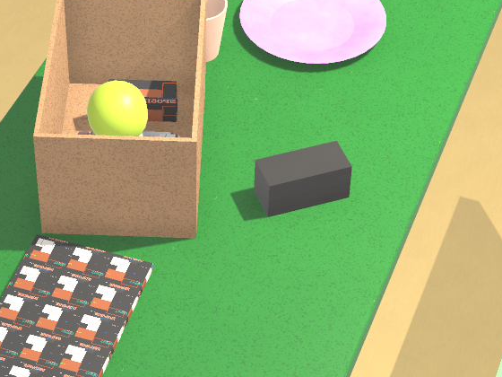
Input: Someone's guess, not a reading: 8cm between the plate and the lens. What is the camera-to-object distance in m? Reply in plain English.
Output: In camera coordinates, the plate has a depth of 2.41 meters.
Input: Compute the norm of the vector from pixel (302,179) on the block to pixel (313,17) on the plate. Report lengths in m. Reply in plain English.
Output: The distance from pixel (302,179) on the block to pixel (313,17) on the plate is 0.4 meters.
